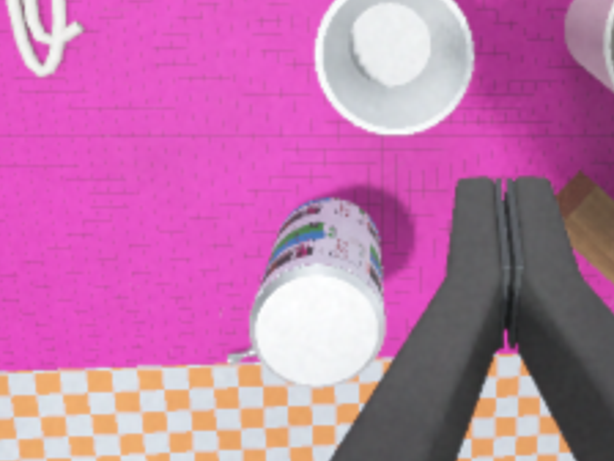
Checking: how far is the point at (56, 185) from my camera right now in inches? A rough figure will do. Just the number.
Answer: 18
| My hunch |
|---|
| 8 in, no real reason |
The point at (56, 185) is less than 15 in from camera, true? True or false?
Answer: False.
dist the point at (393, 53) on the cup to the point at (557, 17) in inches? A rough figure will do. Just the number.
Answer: 4
